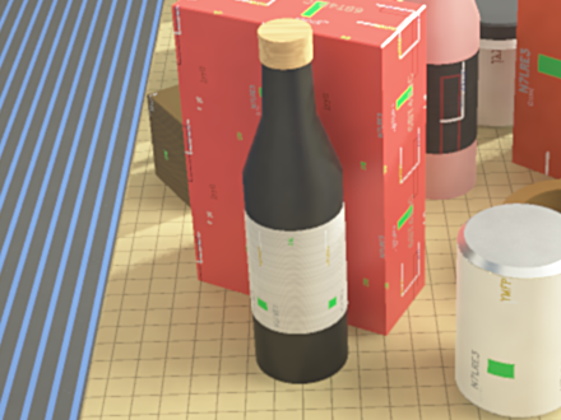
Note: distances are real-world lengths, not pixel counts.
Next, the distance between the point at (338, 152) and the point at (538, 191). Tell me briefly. Roughly 18 centimetres in a straight line.
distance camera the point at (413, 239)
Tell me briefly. About 90.9 centimetres from the camera.
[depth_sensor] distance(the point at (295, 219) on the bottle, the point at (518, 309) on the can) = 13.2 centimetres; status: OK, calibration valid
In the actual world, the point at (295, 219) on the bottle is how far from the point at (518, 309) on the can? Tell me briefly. Straight line: 13.2 centimetres.
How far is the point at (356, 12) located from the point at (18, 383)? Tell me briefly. Straight line: 132.3 centimetres.
